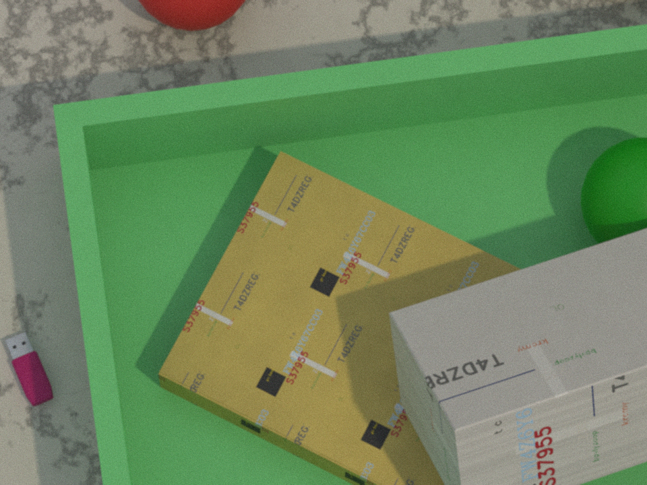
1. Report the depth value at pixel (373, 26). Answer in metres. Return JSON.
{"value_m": 1.67}
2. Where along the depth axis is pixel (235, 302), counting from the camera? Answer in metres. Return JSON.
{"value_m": 1.59}
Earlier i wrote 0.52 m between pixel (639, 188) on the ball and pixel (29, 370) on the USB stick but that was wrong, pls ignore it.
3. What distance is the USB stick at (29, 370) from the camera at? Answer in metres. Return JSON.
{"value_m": 1.6}
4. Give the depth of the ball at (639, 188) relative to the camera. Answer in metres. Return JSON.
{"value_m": 1.57}
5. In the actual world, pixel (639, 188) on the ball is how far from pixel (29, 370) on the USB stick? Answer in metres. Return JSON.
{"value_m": 0.33}
